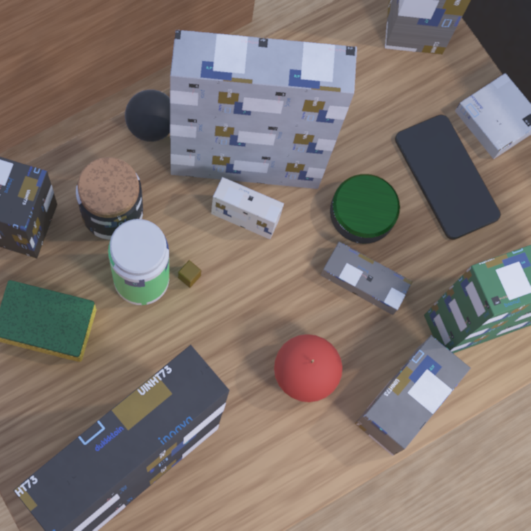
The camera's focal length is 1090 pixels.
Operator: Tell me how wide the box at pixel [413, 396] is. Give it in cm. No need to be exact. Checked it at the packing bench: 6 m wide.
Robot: That 6 m doesn't fit this picture. I'd estimate 6 cm.
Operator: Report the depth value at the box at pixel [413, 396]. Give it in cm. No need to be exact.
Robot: 127 cm
